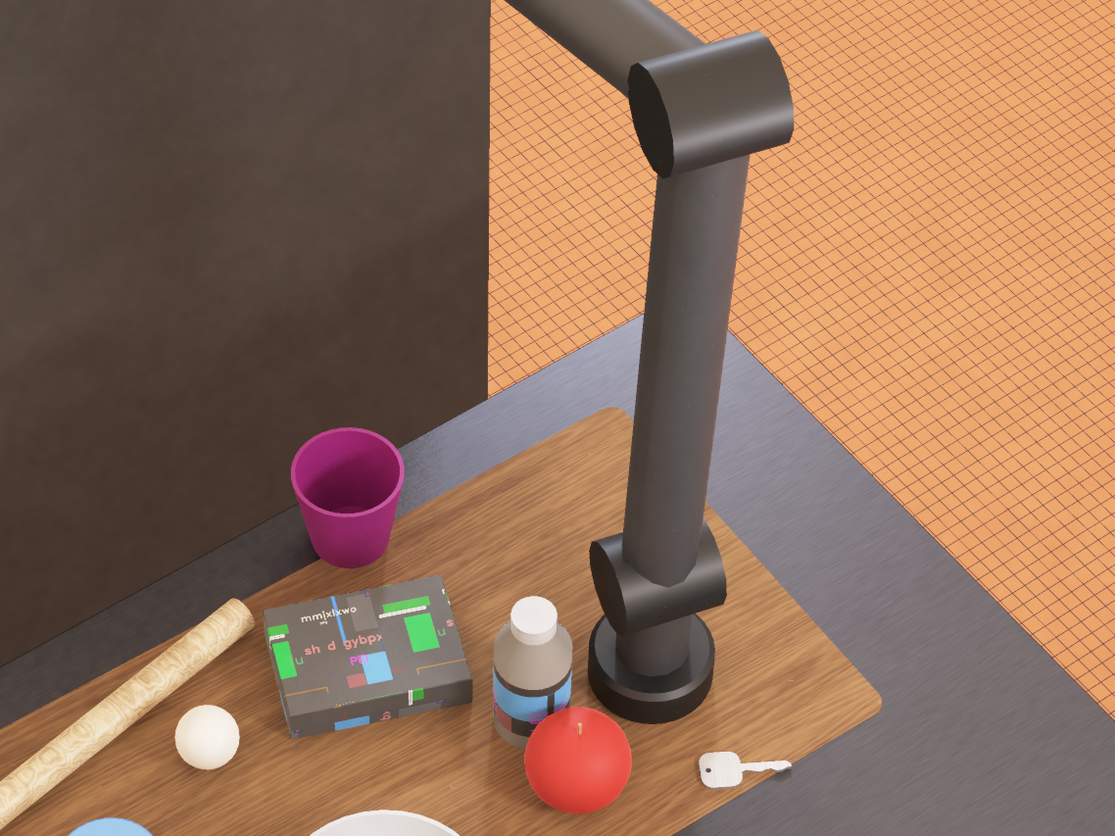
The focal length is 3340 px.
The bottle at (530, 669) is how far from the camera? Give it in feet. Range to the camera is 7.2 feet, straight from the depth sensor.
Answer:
7.2 feet
